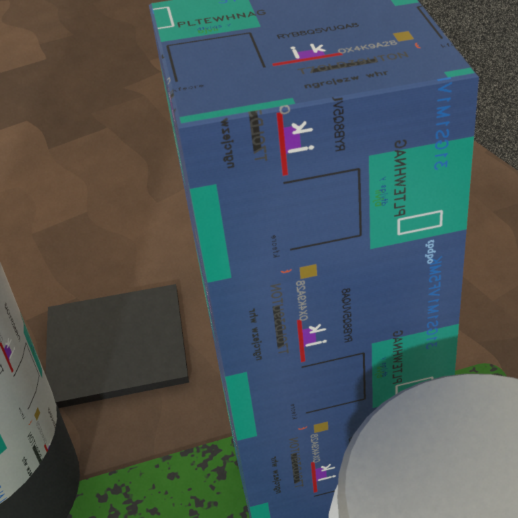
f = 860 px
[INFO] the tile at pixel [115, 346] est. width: 67 millimetres
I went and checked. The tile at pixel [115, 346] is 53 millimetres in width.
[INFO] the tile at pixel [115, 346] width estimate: 53 millimetres
